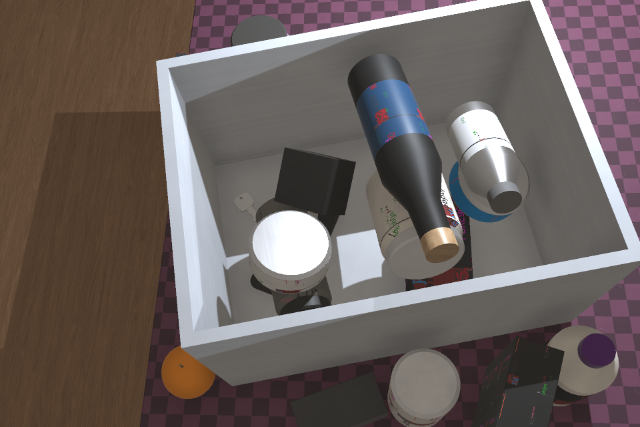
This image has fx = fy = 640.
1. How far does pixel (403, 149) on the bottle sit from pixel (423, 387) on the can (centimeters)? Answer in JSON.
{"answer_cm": 22.6}
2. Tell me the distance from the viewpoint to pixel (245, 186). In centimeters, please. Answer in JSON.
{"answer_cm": 83.6}
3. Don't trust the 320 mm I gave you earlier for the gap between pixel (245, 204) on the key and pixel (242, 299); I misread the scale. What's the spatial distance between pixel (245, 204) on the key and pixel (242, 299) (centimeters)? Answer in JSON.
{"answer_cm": 12.6}
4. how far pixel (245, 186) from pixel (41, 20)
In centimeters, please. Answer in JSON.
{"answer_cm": 137.8}
